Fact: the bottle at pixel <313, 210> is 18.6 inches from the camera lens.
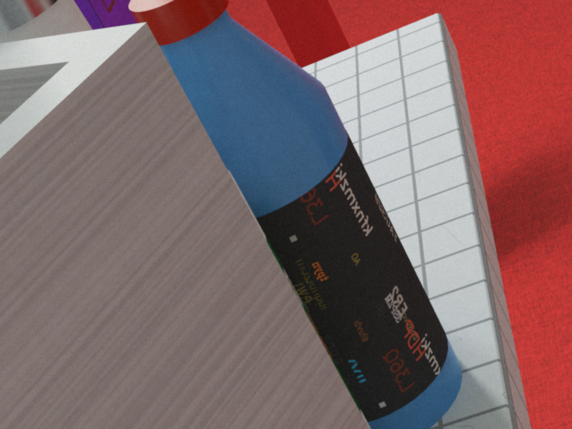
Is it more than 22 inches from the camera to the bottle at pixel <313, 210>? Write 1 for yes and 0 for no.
0

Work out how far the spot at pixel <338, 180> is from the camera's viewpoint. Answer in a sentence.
The distance between the lens and the spot at pixel <338, 180> is 18.8 inches.

